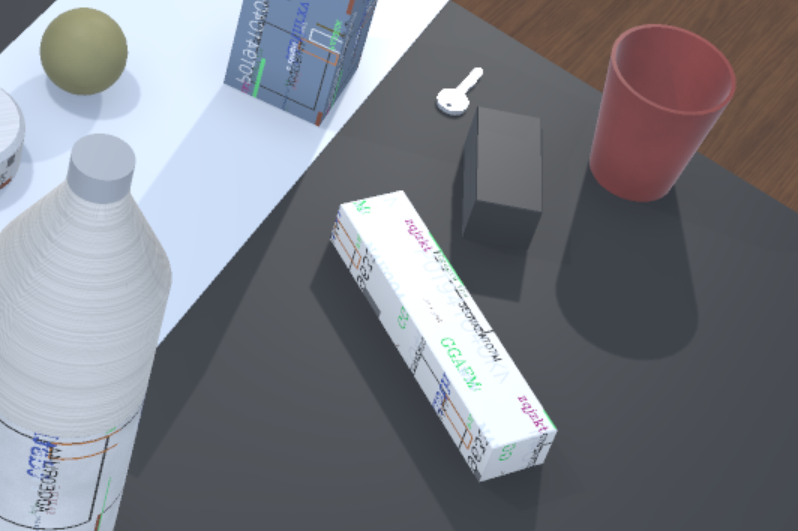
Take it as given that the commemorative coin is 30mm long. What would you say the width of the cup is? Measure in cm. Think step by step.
Distance ≈ 157.6 cm
Edges: (606, 81), (700, 143)
Size in pixels = √((700 − 606)² + (143 − 81)²) = 113 px
Focal length ≈ 2430 px
Physical size = distance × size in pixels ÷ focal length = 157.6 × 113 ÷ 2430 = 7.3 cm
